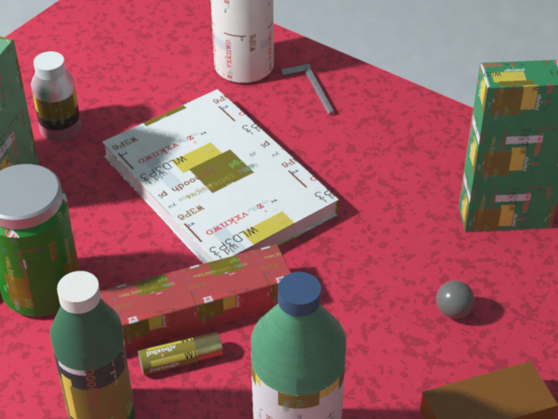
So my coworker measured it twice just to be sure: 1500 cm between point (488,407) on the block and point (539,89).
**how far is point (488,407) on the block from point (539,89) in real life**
Roughly 27.2 cm. The 1500 cm figure must have the wrong number or unit.

